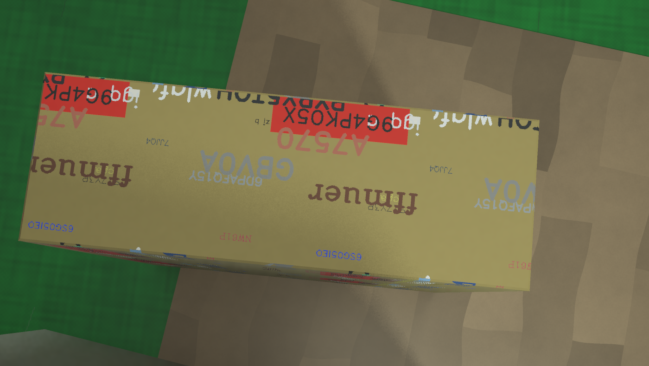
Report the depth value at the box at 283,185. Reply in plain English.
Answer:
Roughly 10.1in.
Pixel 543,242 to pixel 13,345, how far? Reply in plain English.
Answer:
About 12in.
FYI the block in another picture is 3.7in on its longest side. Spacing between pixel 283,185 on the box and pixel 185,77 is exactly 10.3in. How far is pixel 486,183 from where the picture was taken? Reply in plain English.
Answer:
10.7in from the camera.
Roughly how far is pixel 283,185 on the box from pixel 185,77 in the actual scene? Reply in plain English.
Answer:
10.3in
